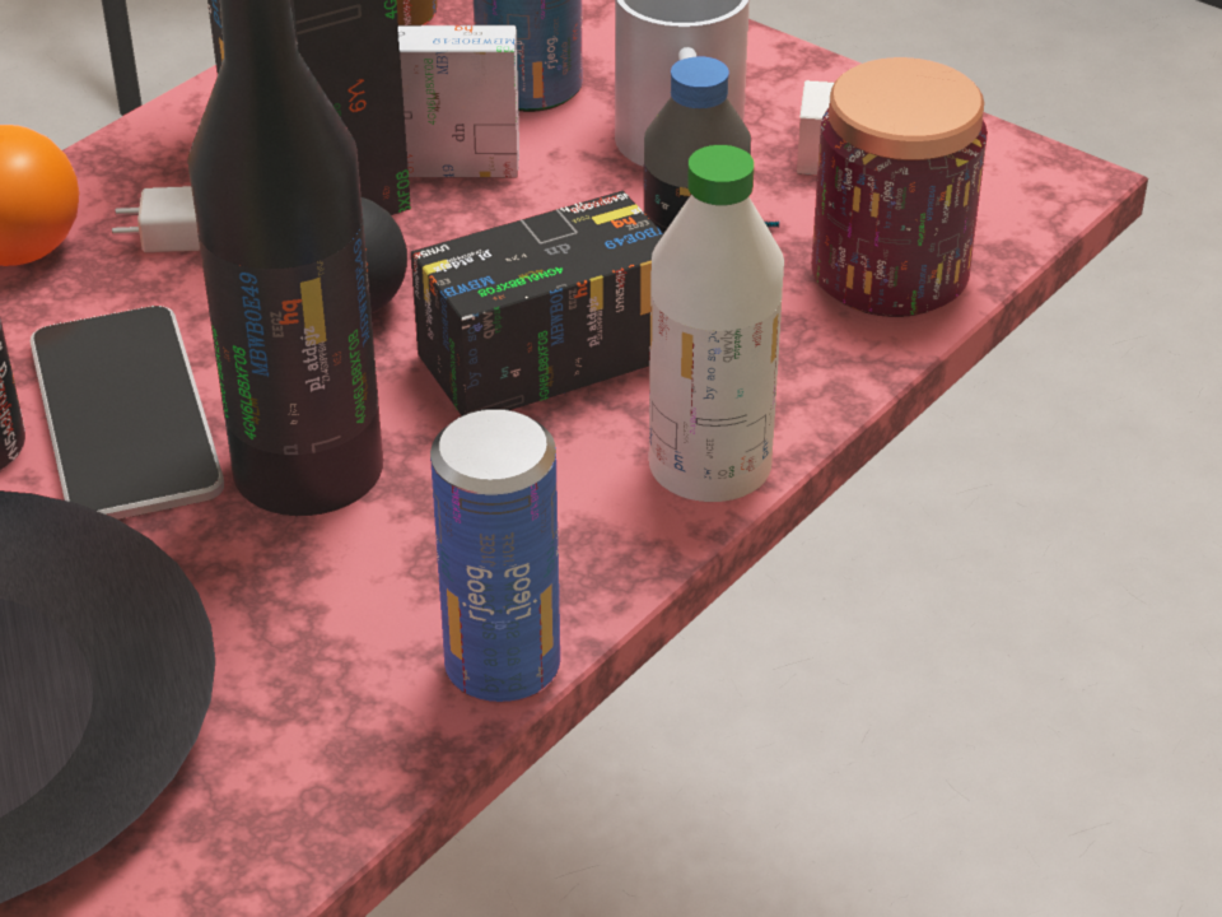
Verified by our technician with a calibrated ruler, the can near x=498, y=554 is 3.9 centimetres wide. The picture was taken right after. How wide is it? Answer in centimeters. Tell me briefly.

3.9 centimetres

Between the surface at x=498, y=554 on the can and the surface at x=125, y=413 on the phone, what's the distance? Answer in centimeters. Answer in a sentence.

I get 22.2 centimetres.

